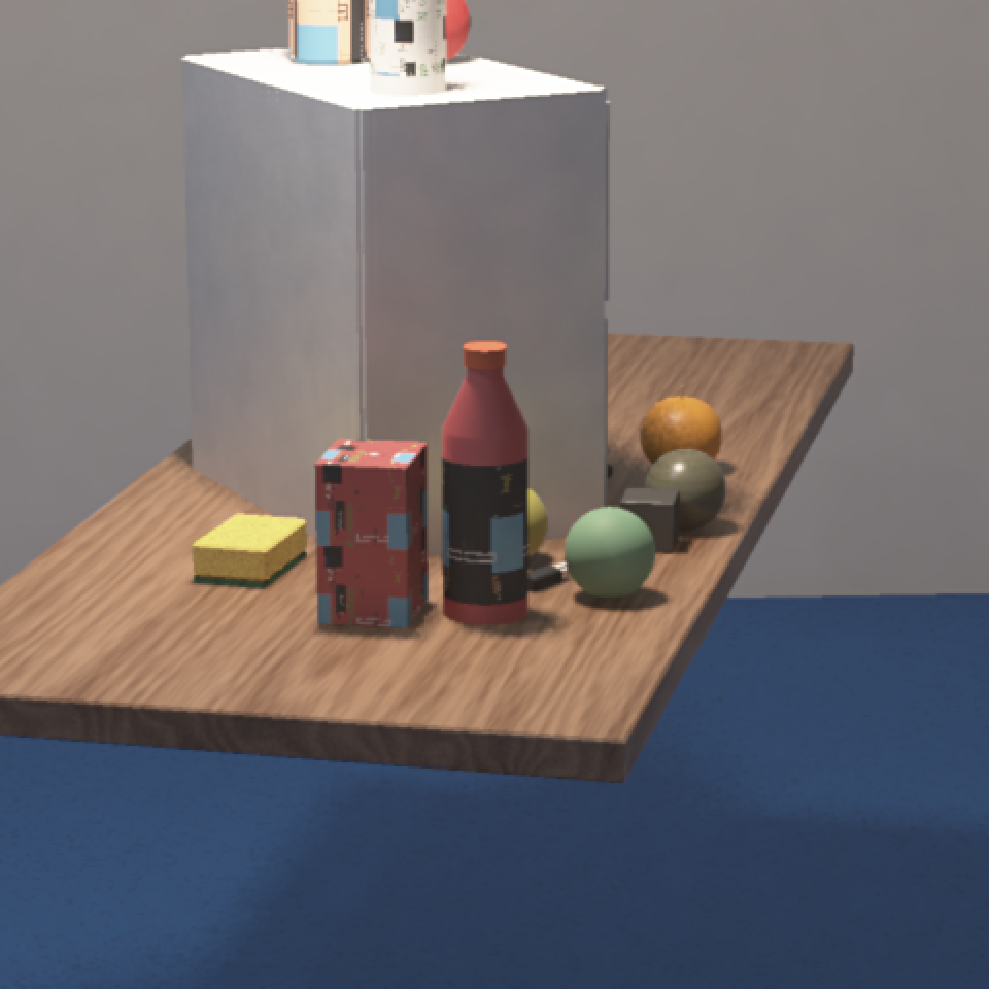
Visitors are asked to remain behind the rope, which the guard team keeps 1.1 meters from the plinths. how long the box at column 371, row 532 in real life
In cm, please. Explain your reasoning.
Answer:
Depth ≈ 242.8 cm
Edge pixels: (371, 441), (371, 625)
Size in the image = 625 − 441 = 184 px
Focal length ≈ 3380 px
True size = depth × size in the image ÷ focal length = 242.8 × 184 ÷ 3380 = 13.2 cm
